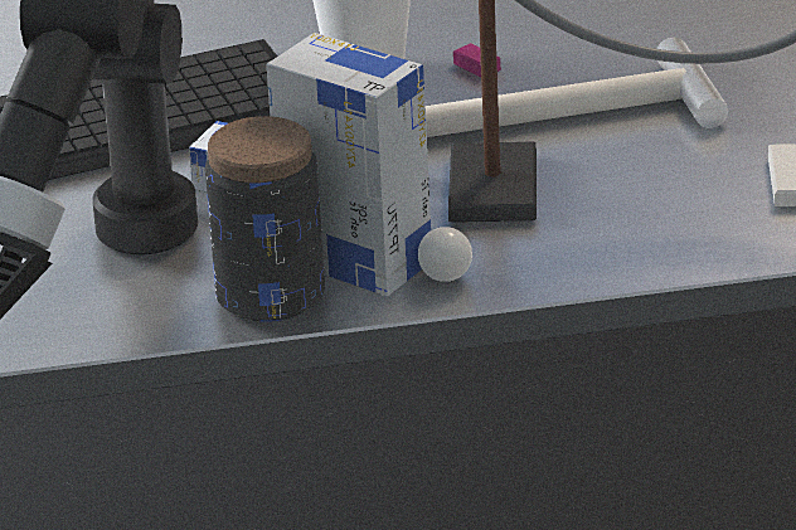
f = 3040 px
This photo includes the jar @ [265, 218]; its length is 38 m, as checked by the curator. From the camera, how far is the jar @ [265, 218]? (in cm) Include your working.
38 m can't be right, so I'll go by the picture.
Real size ≈ 14.5 cm
Edges: (257, 117), (272, 319)
Size in pixels = √((272 − 257)² + (319 − 117)²) = 203 px
Distance = focal length × real size / size in pixels = 3040 × 14.5 / 203 = 217.1 cm
